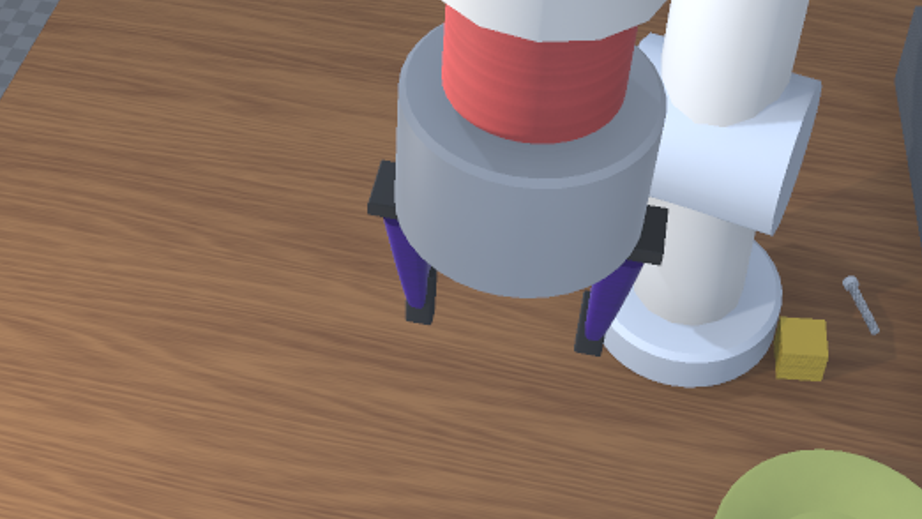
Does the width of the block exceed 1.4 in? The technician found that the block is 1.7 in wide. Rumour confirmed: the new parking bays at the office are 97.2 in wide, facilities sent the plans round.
Yes
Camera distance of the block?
48.8 in
